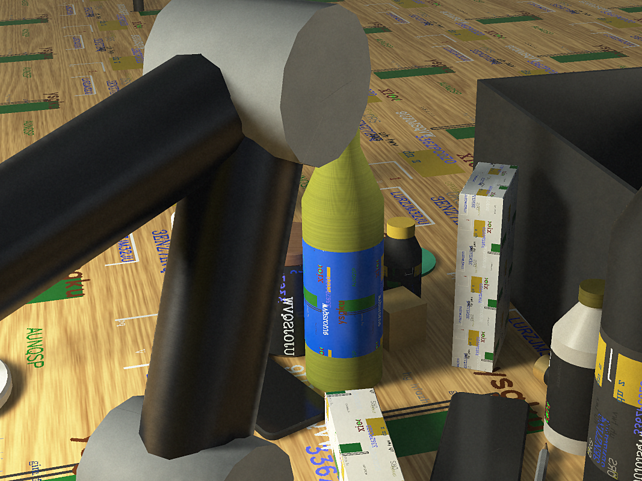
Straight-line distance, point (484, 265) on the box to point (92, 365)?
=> about 405 millimetres
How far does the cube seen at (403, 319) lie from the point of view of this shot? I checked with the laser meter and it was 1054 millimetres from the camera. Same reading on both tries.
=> 1054 millimetres
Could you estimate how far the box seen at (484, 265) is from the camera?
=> about 976 millimetres
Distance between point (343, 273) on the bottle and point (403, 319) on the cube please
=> about 145 millimetres
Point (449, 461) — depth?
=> about 876 millimetres
